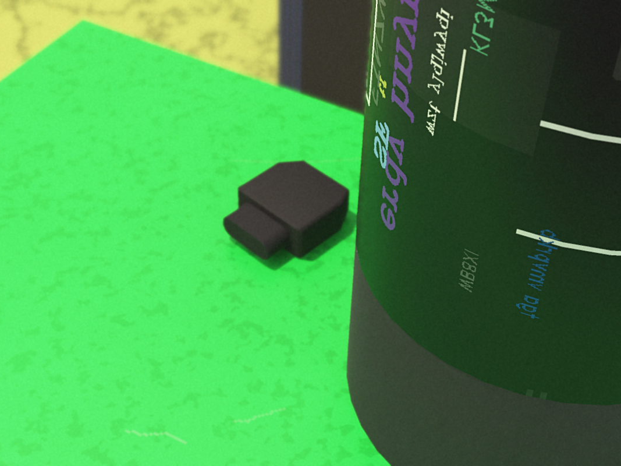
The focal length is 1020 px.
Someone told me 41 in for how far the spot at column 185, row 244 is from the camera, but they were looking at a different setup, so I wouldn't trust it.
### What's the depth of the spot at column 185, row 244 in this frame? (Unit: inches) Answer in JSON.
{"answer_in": 9.8}

